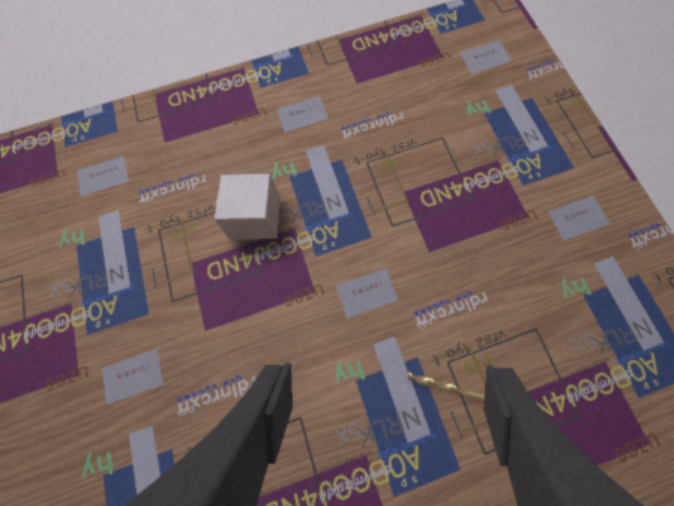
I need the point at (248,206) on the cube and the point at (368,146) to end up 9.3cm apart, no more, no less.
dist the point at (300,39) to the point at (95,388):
29.4cm
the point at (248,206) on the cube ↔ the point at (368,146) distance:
10.2cm
